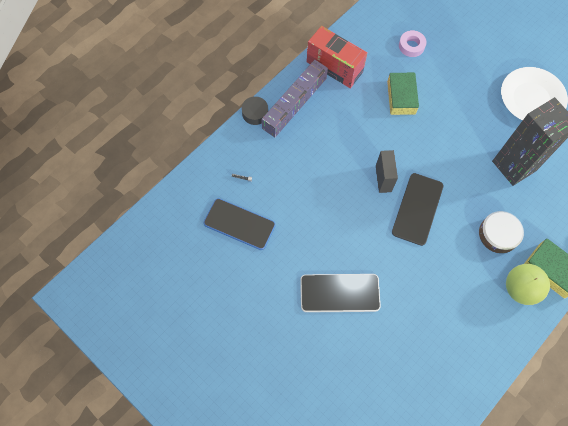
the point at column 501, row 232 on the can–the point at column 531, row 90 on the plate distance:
38 centimeters
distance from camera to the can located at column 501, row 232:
126 centimeters
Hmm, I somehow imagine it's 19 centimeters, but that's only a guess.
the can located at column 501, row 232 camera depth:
126 centimeters
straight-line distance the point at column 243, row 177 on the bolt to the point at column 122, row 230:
28 centimeters
